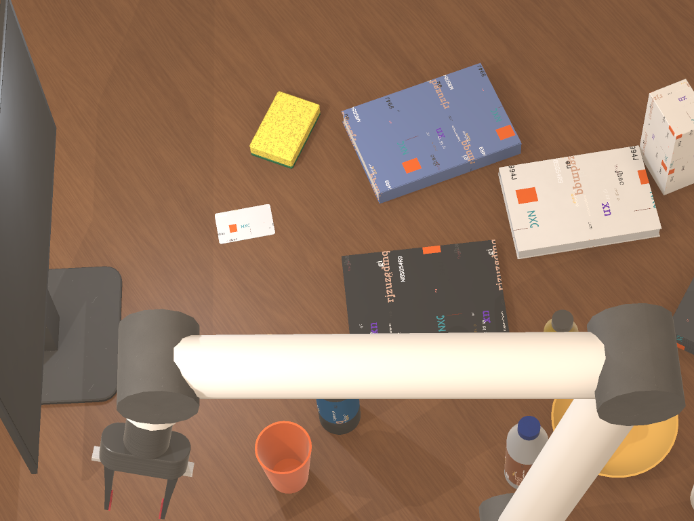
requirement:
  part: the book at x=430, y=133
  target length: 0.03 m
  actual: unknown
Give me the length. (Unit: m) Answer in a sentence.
The longest visible dimension of the book at x=430, y=133 is 0.24 m.

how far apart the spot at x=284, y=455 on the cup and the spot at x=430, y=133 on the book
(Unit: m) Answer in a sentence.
Going straight from the spot at x=284, y=455 on the cup to the spot at x=430, y=133 on the book covers 0.56 m.

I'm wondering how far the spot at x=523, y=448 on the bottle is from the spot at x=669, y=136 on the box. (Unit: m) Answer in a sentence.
The straight-line distance between the spot at x=669, y=136 on the box and the spot at x=523, y=448 on the bottle is 0.53 m.

